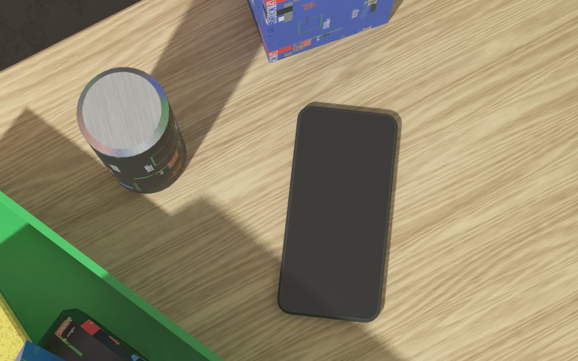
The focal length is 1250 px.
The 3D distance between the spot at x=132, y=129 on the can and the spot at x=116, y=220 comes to 14 cm.
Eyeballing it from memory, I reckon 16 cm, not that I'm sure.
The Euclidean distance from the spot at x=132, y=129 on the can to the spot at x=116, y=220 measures 14 cm.
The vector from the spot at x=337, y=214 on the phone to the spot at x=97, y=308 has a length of 17 cm.
